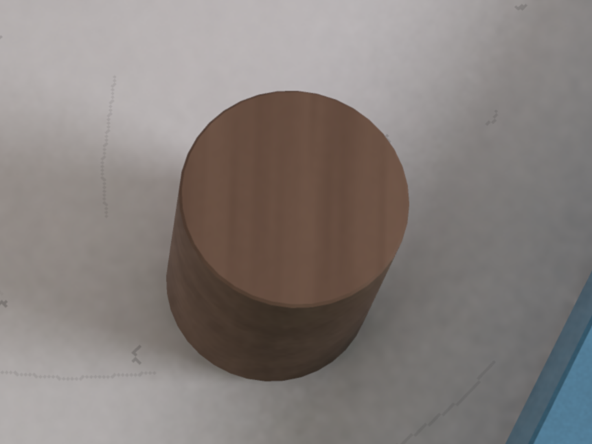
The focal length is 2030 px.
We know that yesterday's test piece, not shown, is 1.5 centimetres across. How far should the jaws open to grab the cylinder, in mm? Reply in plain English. The width across the cylinder works out to 41 mm.
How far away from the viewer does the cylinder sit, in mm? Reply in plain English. The cylinder has a depth from the camera of 368 mm.
